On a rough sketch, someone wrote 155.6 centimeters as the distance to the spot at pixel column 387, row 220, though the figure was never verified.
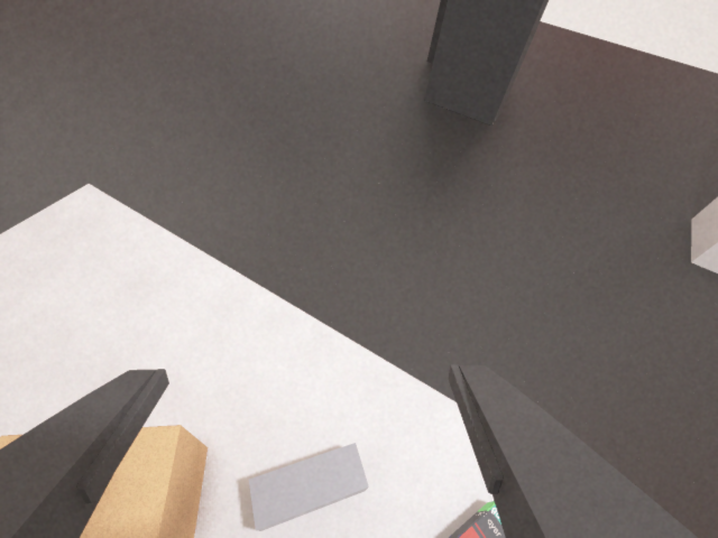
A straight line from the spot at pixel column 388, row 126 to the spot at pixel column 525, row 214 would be 97.3 centimeters long.
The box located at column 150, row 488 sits 24.9 centimeters from the camera.
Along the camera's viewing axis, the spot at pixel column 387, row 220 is 173.9 centimeters out.
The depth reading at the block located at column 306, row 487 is 30.1 centimeters.
